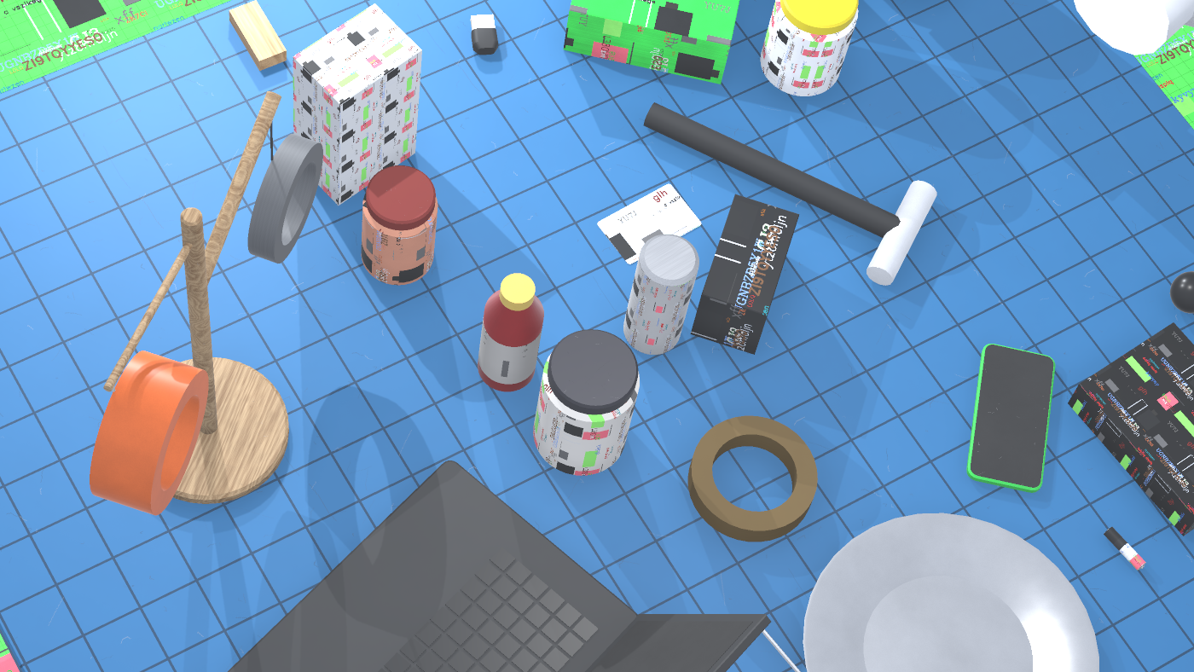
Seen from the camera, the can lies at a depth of 2.14 m.
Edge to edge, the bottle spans 0.05 m.
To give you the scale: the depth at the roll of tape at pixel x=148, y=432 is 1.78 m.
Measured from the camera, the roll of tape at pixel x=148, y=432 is 1.78 m away.
